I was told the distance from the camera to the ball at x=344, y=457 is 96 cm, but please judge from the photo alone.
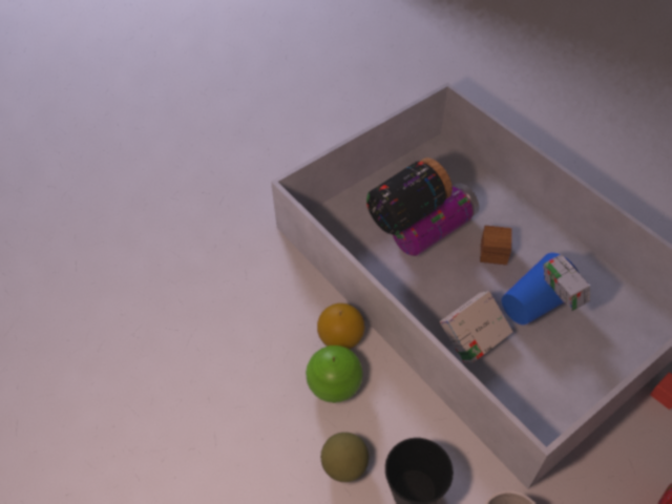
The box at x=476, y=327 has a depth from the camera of 108.5 cm.
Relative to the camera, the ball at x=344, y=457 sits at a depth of 94.8 cm.
